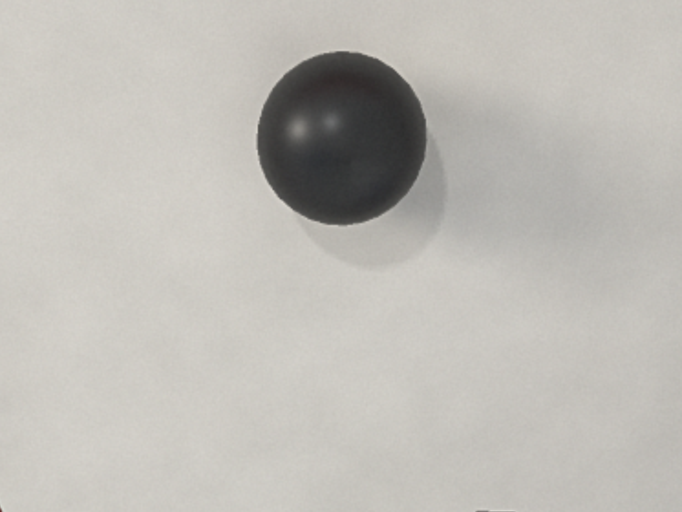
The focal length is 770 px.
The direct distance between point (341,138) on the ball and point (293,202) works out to 0.029 m.
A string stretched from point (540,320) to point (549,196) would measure 0.053 m.
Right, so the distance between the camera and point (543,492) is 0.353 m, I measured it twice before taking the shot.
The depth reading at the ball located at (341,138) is 0.234 m.
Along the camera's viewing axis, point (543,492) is 0.353 m out.
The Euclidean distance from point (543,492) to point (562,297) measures 0.098 m.
